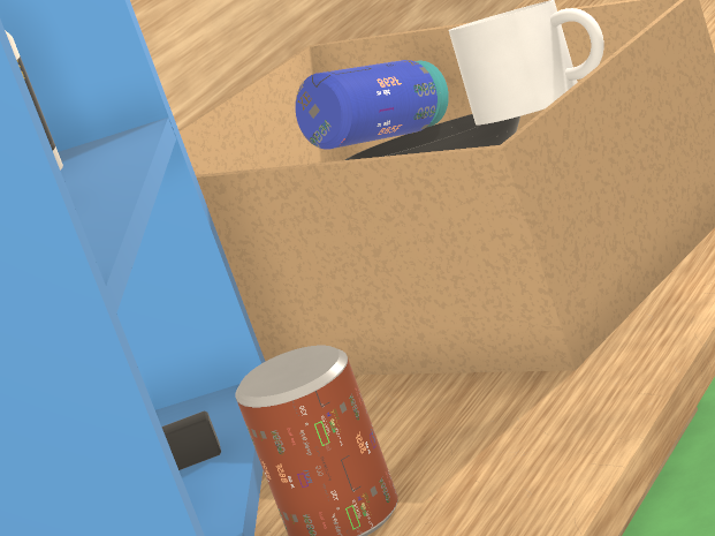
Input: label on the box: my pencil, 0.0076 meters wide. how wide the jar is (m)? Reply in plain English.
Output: That'd be about 0.06 meters.
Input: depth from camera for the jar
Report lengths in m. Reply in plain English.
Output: I'd say 1.68 meters.
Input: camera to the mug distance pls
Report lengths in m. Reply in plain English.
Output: 1.6 meters from the camera.
